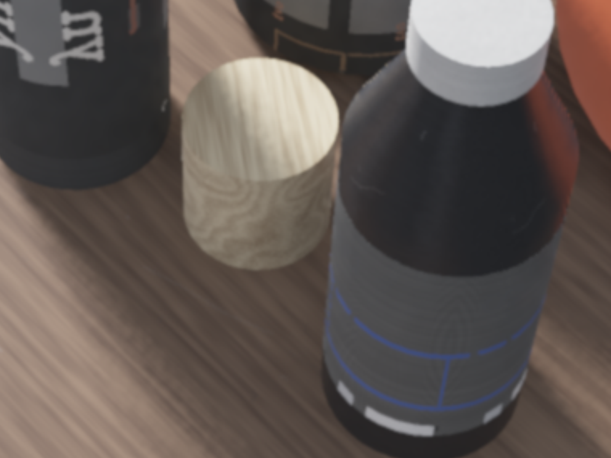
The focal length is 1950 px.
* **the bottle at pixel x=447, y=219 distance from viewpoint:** 43.2 cm
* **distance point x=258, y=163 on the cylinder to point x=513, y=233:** 10.5 cm
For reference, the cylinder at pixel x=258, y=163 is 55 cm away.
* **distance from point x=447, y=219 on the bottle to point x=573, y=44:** 17.3 cm
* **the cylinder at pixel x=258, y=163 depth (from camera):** 55 cm
